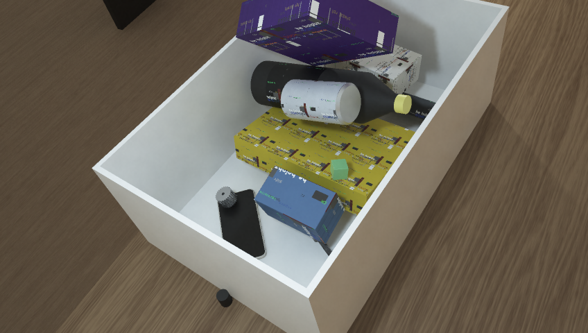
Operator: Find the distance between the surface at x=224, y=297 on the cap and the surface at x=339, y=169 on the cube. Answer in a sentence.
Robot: I'd say 27.6 cm.
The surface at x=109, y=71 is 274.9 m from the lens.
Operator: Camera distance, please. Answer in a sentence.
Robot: I think there's been a mix-up: it looks like 274.9 cm, not 274.9 m.
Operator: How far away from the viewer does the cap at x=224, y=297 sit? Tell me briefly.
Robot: Approximately 78.9 cm.
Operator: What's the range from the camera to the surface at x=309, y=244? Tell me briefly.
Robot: Roughly 85 cm.
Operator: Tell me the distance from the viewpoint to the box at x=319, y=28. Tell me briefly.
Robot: Maybe 70.2 cm.
